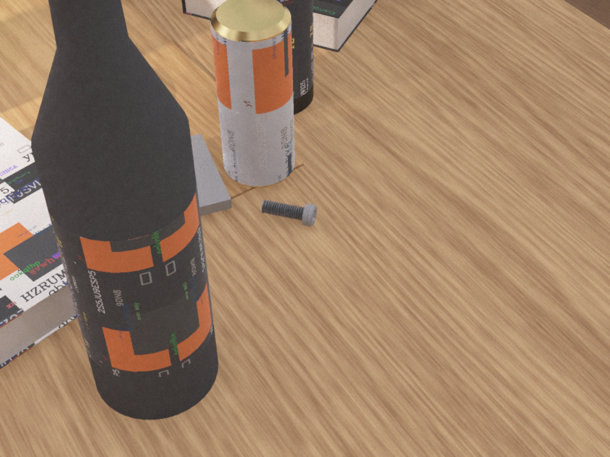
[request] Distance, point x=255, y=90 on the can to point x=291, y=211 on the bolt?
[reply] 0.091 meters.
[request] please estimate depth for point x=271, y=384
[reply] 0.591 meters.
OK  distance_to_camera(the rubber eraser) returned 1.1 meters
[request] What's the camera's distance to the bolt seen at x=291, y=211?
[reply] 0.684 meters.
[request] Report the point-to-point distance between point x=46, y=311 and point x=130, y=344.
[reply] 0.107 meters.
